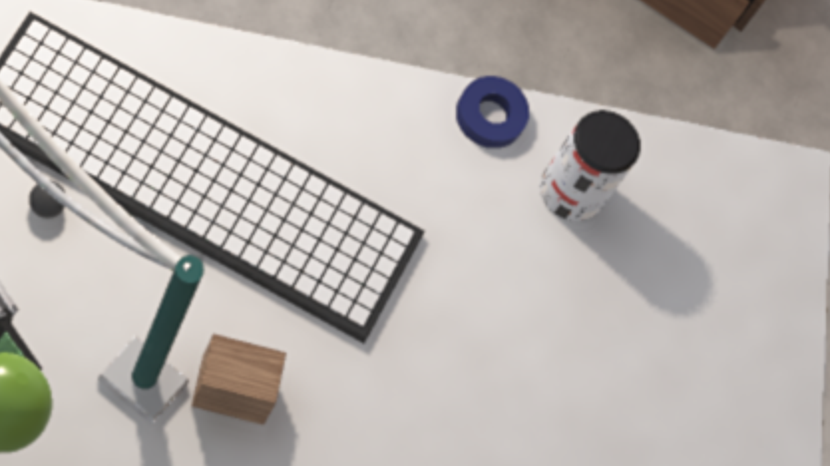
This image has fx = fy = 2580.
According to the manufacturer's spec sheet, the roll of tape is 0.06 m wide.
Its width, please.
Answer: 0.06 m.
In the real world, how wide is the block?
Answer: 0.06 m.
